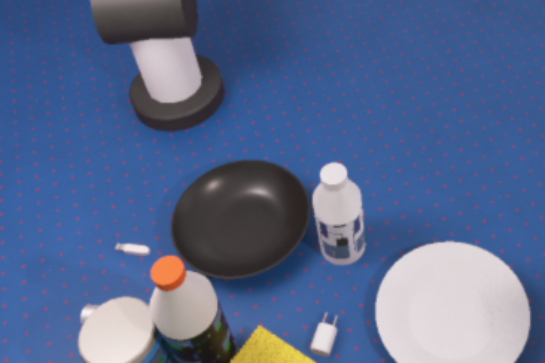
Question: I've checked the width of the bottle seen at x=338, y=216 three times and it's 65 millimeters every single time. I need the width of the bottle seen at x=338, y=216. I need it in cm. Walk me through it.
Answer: True span = 6.5 cm, as given
So the width is 6.5 cm.
